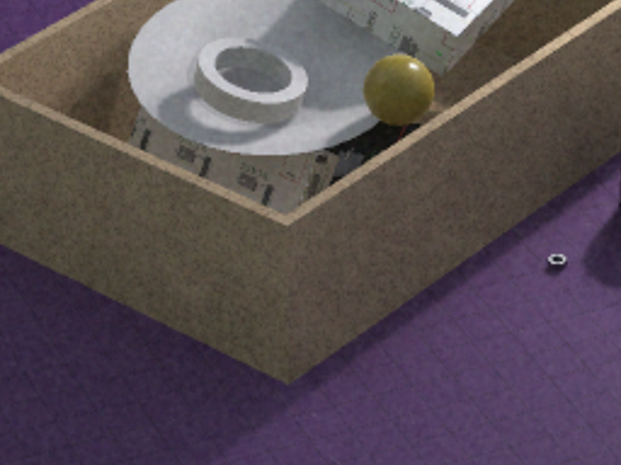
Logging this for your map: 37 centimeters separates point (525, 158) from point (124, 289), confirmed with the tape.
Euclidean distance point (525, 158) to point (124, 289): 37 centimeters.
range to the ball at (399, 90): 285 centimeters.
